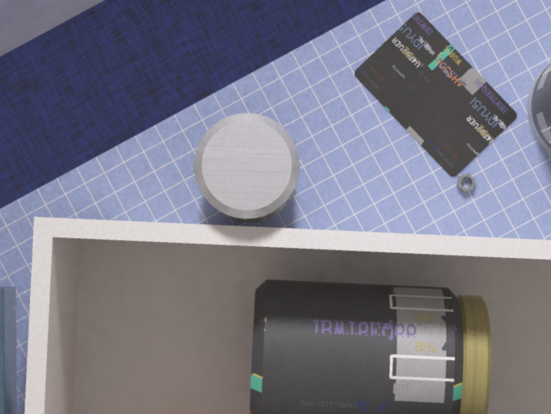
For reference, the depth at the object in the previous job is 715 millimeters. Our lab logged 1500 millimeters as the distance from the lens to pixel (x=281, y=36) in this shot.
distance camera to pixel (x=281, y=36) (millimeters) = 1500
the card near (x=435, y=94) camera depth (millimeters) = 749
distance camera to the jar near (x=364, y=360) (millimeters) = 668
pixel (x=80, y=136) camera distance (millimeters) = 1496
